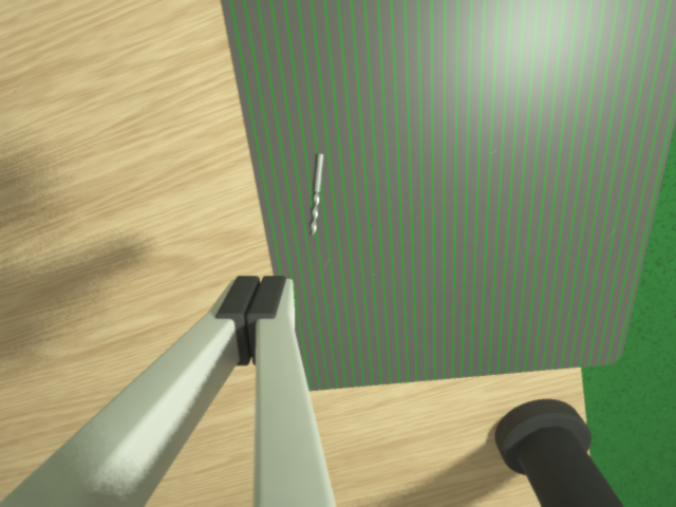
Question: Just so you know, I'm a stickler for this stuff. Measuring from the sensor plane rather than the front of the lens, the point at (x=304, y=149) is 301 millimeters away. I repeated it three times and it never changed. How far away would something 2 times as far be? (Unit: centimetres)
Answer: 60.2 centimetres.

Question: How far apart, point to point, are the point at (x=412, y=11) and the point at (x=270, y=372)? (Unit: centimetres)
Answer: About 27.2 centimetres.

